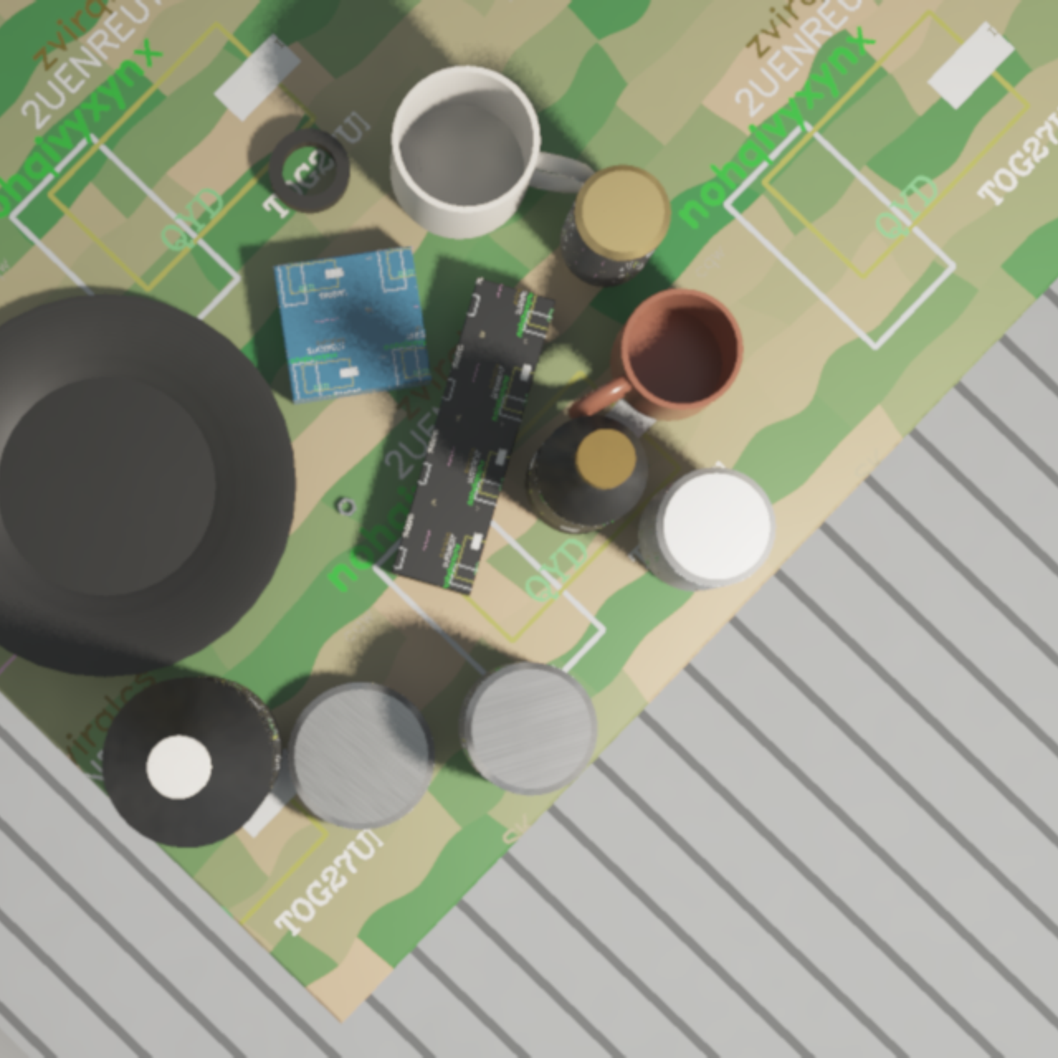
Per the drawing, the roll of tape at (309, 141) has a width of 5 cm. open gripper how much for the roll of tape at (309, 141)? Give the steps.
Actual span = 5.0 cm (your figure)
So the width is 5.0 cm.
